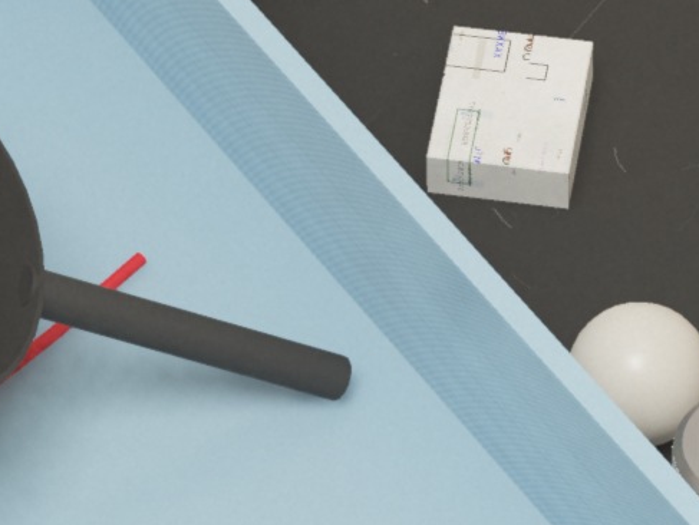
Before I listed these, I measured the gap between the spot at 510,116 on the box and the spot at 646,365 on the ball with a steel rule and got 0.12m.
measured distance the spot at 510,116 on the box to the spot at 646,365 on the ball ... 0.12m
